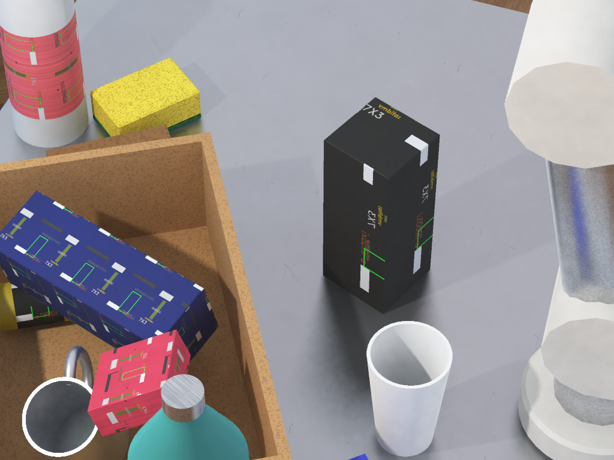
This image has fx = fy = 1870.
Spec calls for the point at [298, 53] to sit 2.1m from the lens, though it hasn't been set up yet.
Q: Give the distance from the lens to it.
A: Roughly 1.98m.
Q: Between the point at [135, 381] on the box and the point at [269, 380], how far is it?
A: My estimate is 0.11m.
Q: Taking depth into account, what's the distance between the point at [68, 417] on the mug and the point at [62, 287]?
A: Somewhere around 0.11m.
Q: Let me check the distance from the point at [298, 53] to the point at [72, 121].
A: About 0.26m.
